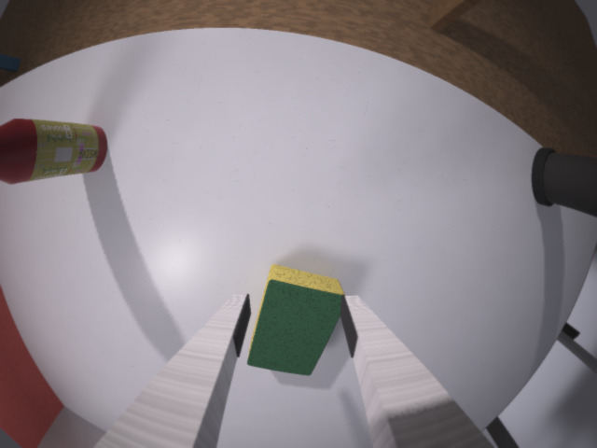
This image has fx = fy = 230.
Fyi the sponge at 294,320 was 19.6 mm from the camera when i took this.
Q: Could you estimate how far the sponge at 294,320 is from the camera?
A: About 19.6 centimetres, going by the photo. Is 19.6 mm a typo?
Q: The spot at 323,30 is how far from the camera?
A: 82.9 centimetres
